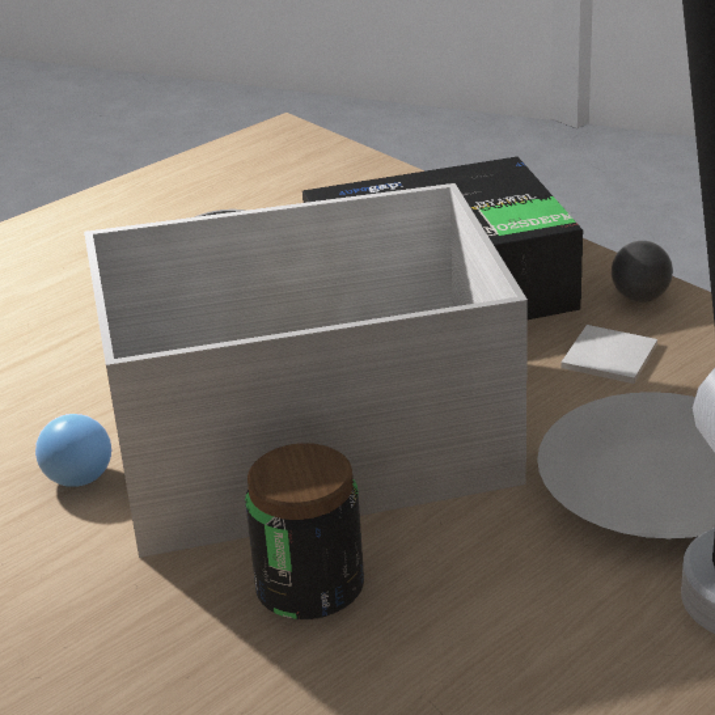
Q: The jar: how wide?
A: about 2.9 in
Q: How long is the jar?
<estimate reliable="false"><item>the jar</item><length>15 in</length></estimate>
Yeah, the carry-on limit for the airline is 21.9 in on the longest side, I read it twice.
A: about 4.7 in
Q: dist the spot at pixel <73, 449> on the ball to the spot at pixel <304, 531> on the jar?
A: about 9.7 in
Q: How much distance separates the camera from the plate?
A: about 48.3 in
